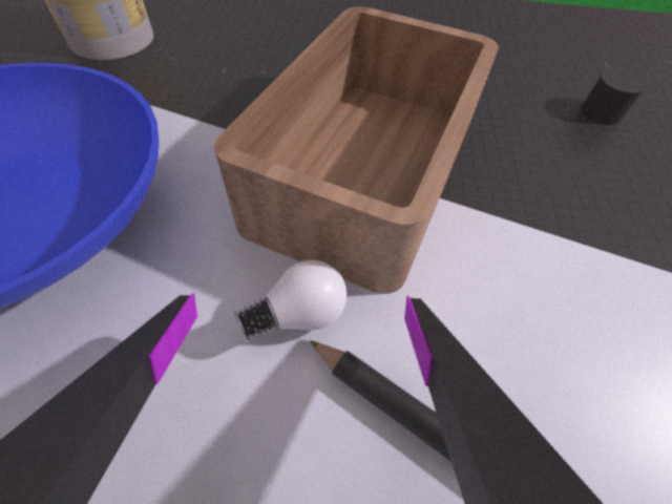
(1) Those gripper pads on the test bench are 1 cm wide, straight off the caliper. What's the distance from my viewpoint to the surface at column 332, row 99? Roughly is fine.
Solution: 24 cm
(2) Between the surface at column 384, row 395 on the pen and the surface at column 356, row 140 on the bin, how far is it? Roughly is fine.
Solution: 15 cm
